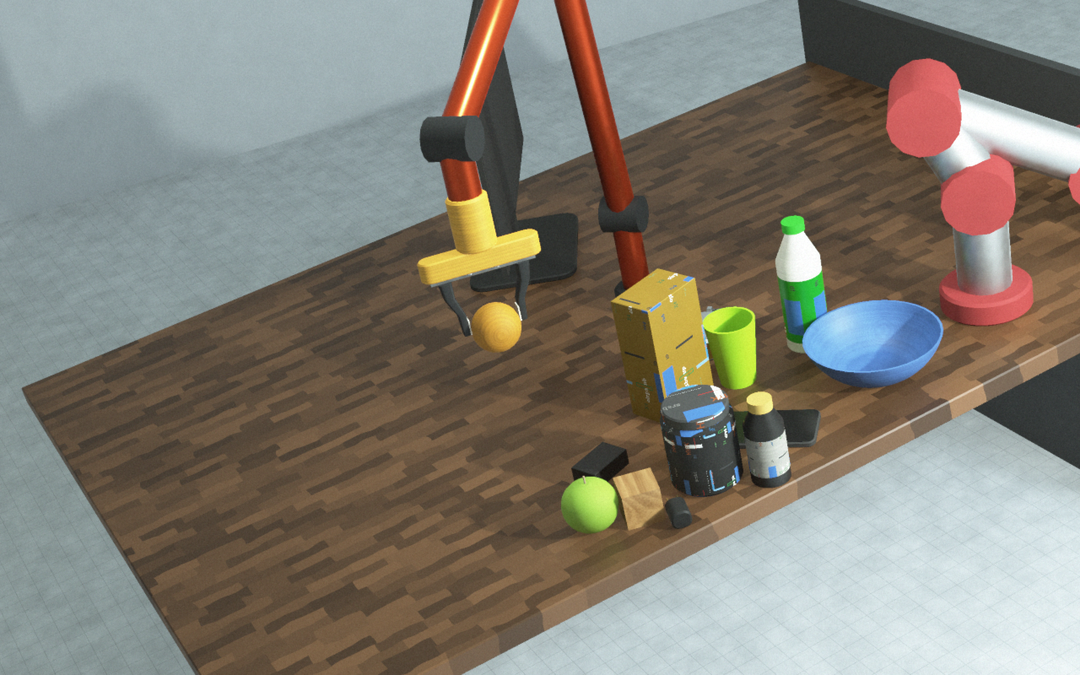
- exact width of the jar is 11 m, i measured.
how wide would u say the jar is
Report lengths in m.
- I think there's been a mix-up: it looks like 0.09 m, not 11 m.
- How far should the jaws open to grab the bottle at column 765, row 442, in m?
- 0.05 m
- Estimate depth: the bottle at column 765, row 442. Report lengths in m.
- 2.06 m
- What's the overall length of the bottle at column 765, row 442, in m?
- 0.12 m
